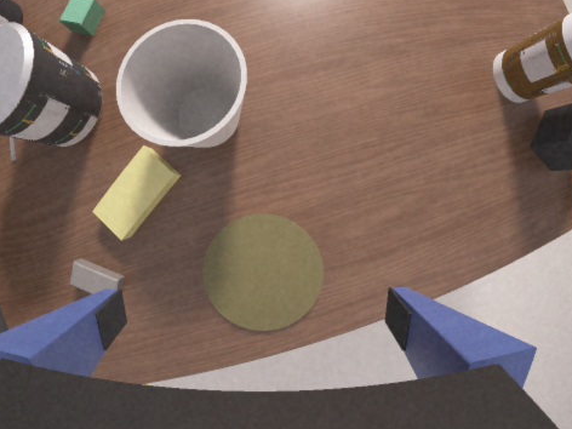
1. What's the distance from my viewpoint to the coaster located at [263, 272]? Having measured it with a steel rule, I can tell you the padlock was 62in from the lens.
10.7in
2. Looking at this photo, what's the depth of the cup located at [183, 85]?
9.5in
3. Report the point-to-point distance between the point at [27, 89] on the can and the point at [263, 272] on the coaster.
8.4in
